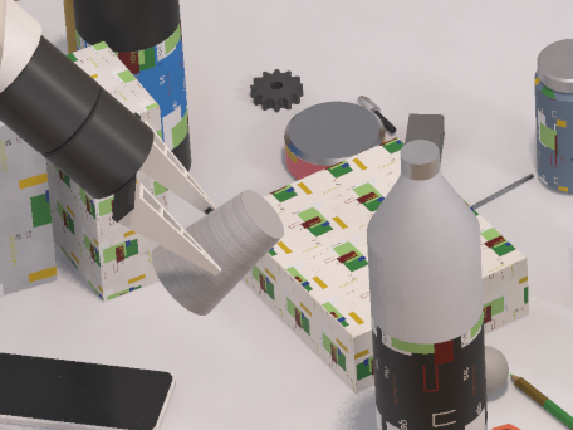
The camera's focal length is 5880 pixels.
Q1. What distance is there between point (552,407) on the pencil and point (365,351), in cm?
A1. 16

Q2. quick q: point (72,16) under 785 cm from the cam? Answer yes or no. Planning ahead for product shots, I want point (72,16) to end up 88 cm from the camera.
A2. Yes.

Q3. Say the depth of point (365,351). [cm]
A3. 473

